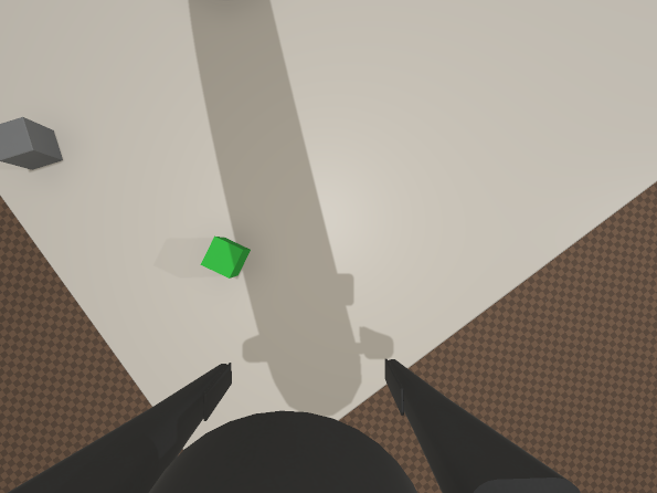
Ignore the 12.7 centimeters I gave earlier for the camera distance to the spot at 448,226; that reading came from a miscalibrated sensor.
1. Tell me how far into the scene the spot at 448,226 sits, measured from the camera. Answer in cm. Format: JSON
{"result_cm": 31.8}
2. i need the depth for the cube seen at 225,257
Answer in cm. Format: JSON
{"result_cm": 28.3}
